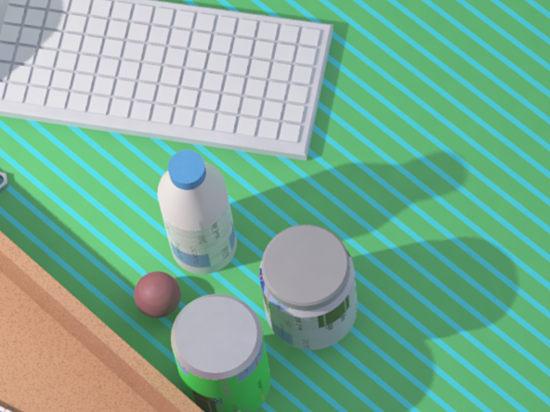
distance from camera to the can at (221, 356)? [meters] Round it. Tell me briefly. Seen from the camera, the can at (221, 356) lies at a depth of 2.1 m.
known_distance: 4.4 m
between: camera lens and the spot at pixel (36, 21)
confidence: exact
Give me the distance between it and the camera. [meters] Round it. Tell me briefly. Measured from the camera, the spot at pixel (36, 21) is 4.4 m away.
